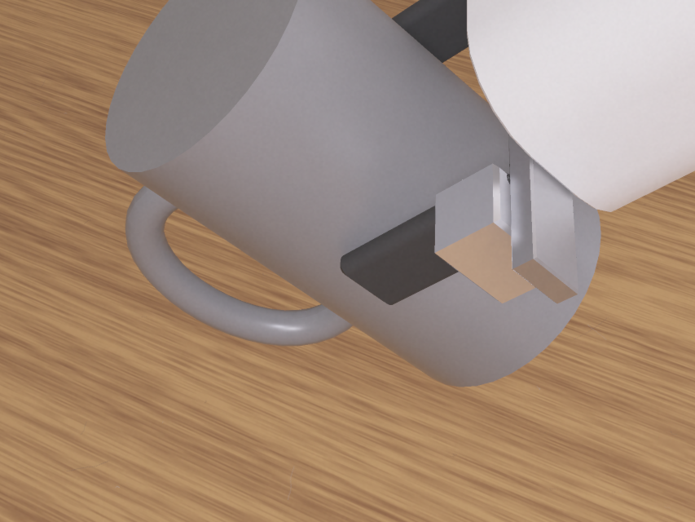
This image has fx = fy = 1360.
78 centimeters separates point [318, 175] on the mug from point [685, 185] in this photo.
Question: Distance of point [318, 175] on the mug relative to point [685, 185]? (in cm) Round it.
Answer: Straight line: 78 centimeters.

